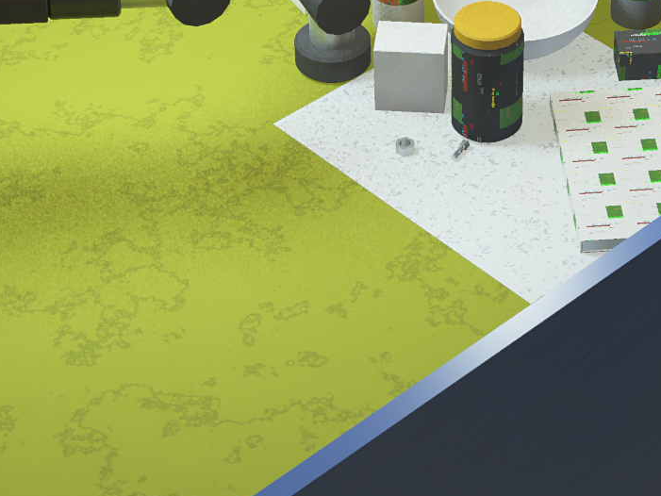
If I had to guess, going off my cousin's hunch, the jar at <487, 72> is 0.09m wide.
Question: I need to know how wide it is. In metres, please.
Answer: I'd estimate 0.08m.

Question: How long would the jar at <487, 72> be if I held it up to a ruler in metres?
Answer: 0.15m, roughly.

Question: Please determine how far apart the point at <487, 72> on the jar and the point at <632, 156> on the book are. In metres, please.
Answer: They're about 0.18m apart.

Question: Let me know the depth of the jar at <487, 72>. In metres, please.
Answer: Looks like 2.55m.

